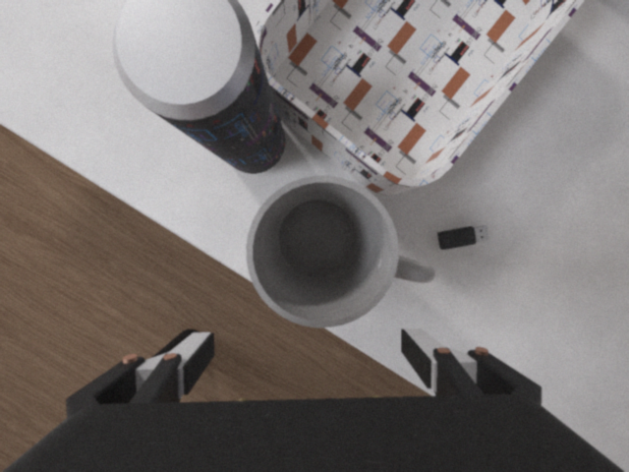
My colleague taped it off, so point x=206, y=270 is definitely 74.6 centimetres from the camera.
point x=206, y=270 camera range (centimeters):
74.6
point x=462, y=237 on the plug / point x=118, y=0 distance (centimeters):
28.7
